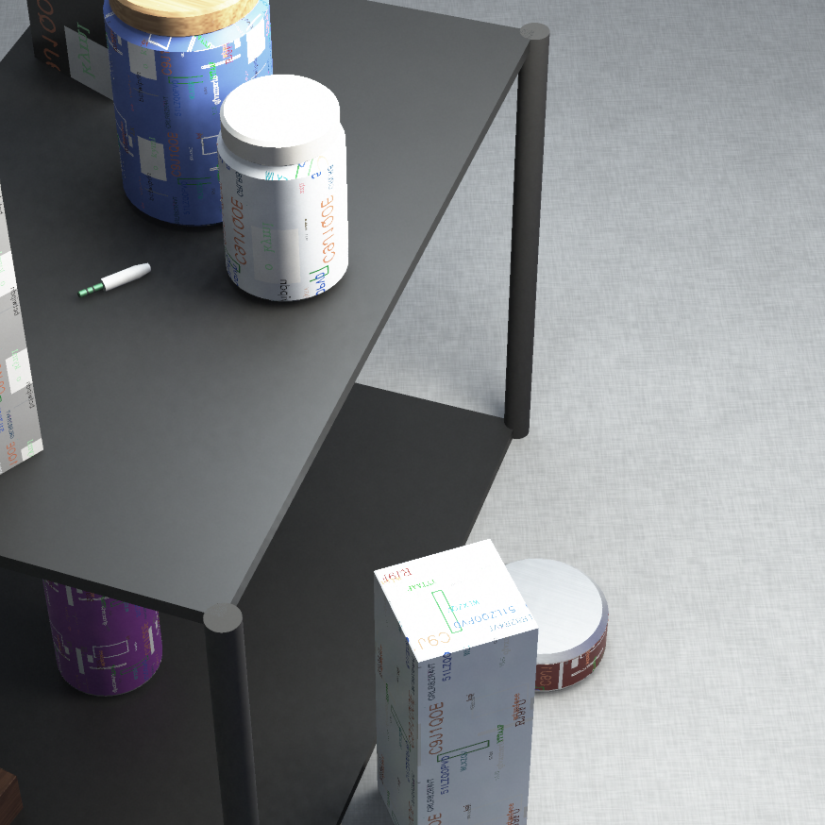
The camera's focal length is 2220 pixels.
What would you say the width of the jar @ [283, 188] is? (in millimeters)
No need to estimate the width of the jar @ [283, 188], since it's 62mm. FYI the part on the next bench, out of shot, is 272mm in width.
62mm
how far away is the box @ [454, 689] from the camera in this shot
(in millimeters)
approximately 1163mm
